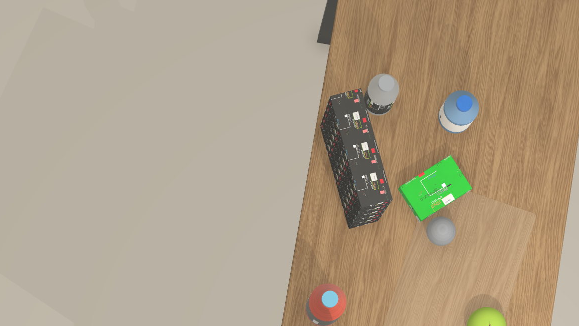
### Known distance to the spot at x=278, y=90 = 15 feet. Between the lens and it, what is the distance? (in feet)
15 feet.

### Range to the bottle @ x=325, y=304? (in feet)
11.2 feet.

